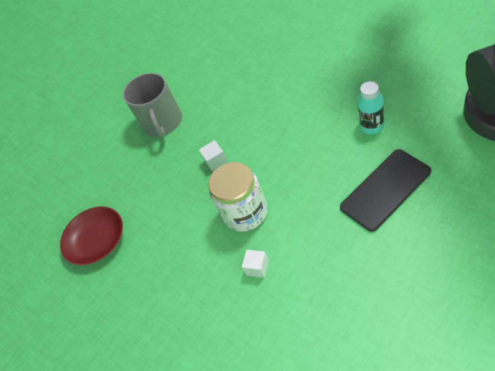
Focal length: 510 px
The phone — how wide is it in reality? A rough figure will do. Roughly 0.08 meters.
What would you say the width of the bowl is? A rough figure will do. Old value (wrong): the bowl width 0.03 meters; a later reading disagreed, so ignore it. Roughly 0.12 meters.
